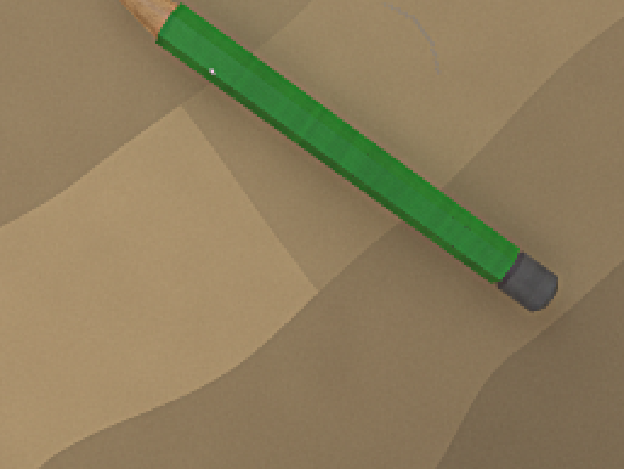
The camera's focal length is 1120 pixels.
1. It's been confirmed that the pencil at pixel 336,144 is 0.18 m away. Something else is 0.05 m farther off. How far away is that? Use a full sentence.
It works out to 0.23 m.
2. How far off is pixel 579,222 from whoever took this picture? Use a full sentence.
Pixel 579,222 has a depth from the camera of 0.186 m.
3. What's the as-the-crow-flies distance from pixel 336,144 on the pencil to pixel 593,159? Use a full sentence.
The segment joining pixel 336,144 on the pencil and pixel 593,159 has a length of 0.042 m.
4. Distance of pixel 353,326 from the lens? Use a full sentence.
The camera is separated from pixel 353,326 by 0.194 m.
